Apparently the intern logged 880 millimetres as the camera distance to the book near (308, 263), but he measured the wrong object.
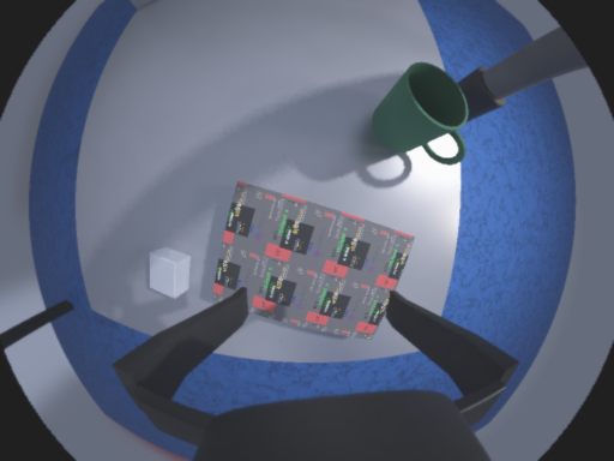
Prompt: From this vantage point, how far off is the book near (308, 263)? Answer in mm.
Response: around 213 millimetres

